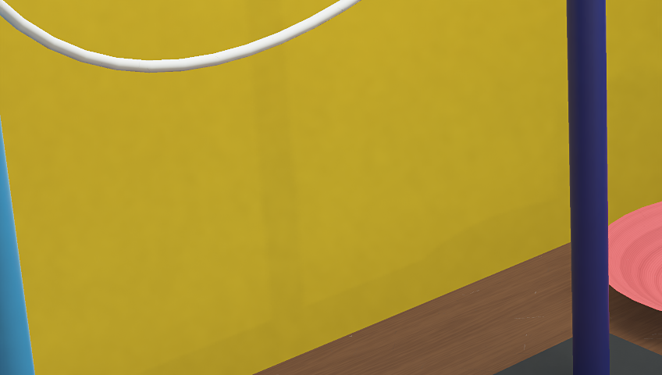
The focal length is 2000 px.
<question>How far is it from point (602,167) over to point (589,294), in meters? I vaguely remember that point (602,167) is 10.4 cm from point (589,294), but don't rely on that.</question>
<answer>0.073 m</answer>
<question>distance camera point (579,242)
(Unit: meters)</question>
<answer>1.063 m</answer>
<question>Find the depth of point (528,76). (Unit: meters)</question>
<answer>1.507 m</answer>
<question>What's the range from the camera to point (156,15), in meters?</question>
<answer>1.279 m</answer>
